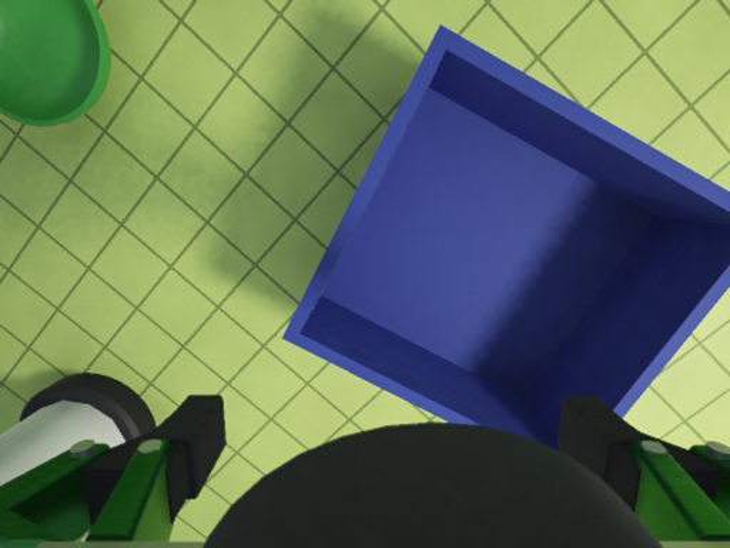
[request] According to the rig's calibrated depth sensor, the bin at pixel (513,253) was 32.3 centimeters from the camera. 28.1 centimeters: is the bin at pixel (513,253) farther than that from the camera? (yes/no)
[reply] yes
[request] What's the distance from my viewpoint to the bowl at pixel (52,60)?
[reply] Depth: 30.5 centimeters.
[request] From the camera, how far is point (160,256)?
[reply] 34.5 centimeters from the camera.
